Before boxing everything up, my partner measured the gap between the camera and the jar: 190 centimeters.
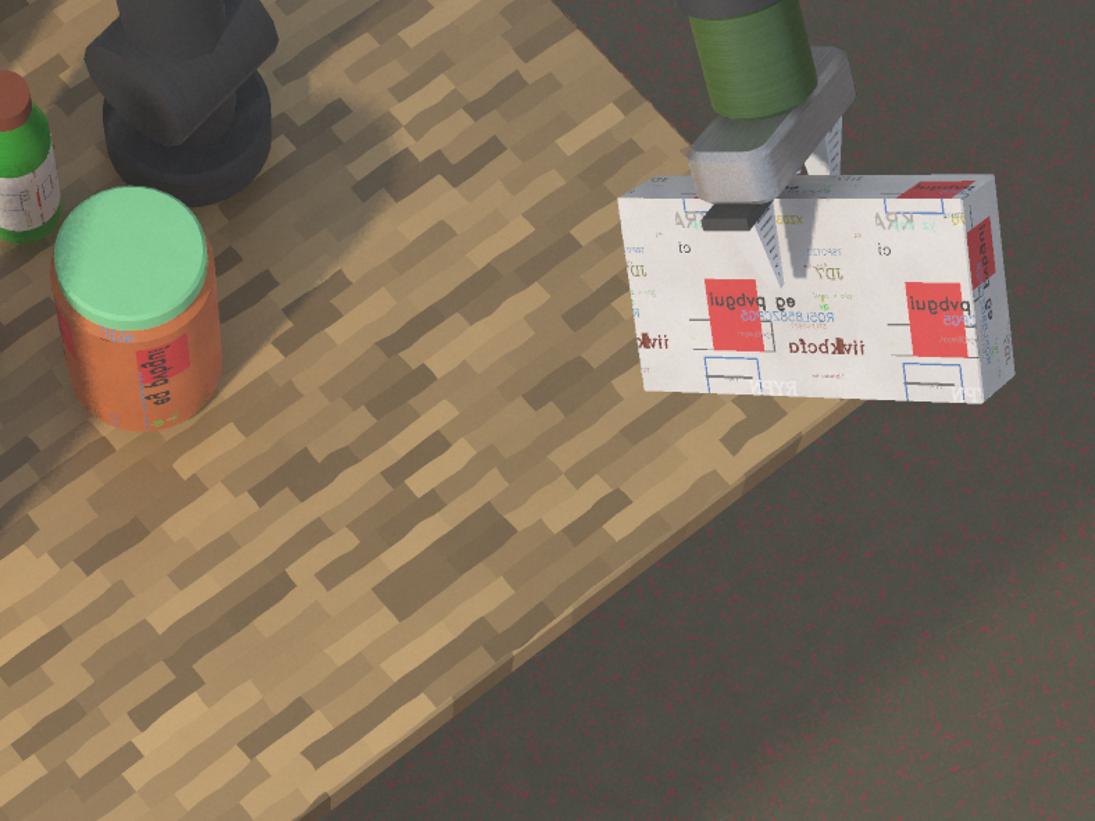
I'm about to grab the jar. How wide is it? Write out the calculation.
Depth ≈ 190.0 cm (as stated)
Edge pixels: (58, 318), (217, 298)
Size in the image = √((217 - 58)² + (318 - 298)²) = 160 px
Focal length ≈ 3150 px
True size = depth · size in the image / focal length = 190.0 · 160 / 3150 = 9.7 cm
